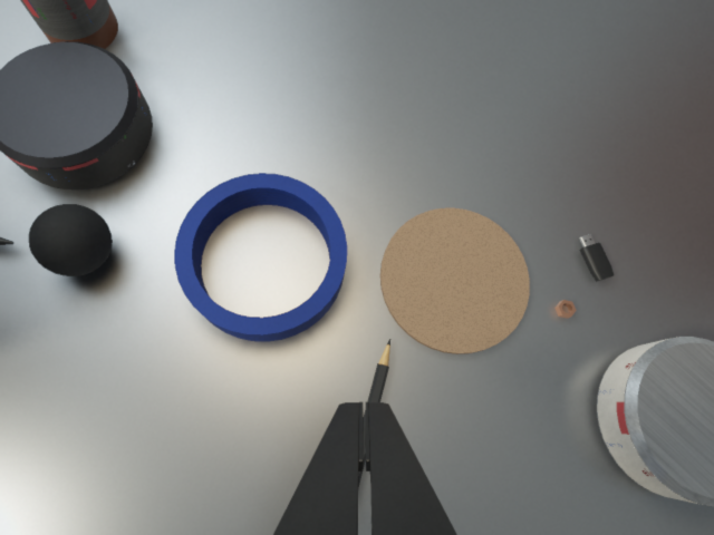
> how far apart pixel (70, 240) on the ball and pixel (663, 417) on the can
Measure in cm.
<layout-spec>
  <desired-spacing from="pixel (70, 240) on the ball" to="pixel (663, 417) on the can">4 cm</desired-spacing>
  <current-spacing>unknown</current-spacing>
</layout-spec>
32 cm
